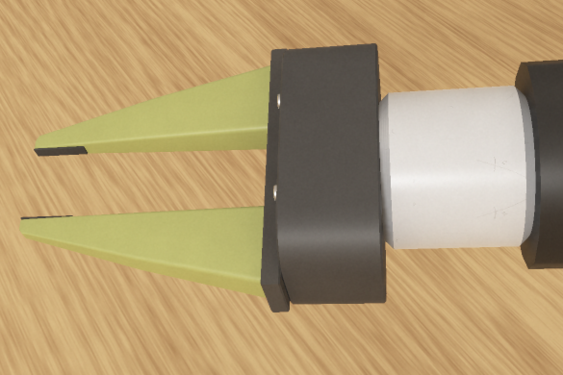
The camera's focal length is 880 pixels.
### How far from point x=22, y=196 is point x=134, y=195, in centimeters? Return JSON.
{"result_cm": 7}

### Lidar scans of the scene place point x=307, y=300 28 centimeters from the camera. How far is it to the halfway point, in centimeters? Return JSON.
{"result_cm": 14}

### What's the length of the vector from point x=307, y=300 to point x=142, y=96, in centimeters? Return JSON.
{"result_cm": 38}

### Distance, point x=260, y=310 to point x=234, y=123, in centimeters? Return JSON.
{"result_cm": 20}

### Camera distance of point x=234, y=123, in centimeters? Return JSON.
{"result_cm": 30}

